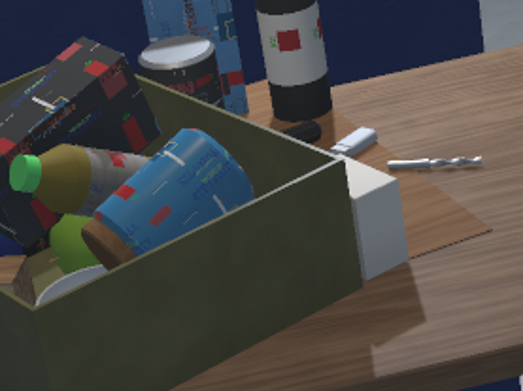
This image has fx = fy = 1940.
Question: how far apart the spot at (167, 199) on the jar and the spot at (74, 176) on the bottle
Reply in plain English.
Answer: The Euclidean distance from the spot at (167, 199) on the jar to the spot at (74, 176) on the bottle measures 9 cm.

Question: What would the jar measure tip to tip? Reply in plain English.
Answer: The true length of the jar, not its pixel size, is 13 cm.

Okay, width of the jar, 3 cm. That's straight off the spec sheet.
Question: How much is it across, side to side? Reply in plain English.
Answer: Measured across, the jar comes to 3 cm.

